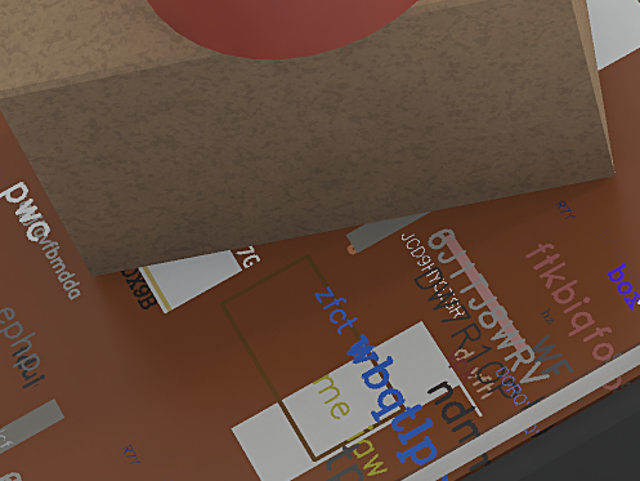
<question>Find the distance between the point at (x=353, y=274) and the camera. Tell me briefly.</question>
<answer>The scene depth at the point at (x=353, y=274) is 448mm.</answer>
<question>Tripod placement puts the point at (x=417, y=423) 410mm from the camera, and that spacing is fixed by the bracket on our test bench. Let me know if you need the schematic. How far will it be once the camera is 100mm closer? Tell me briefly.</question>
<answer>That would be 310mm.</answer>
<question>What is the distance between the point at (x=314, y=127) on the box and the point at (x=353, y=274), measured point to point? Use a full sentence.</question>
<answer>The 3D distance between the point at (x=314, y=127) on the box and the point at (x=353, y=274) comes to 28mm.</answer>
